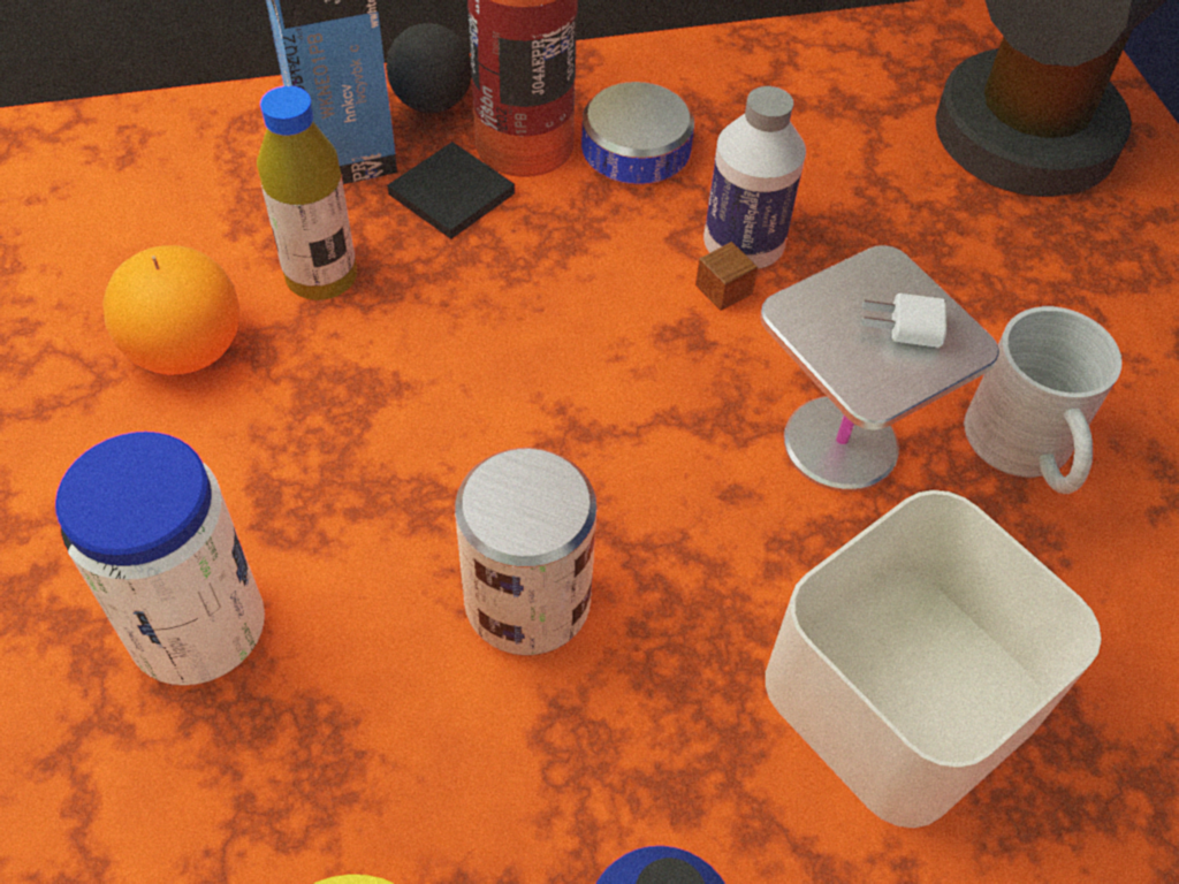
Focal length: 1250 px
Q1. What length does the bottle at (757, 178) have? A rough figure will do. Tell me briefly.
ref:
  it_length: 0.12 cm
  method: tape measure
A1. That 0.12 cm doesn't fit this picture. I'd estimate 0.12 m.

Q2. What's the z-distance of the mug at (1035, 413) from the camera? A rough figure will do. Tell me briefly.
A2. The depth is 0.75 m.

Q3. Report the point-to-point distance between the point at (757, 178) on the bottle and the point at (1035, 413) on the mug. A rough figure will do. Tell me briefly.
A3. Straight line: 0.24 m.

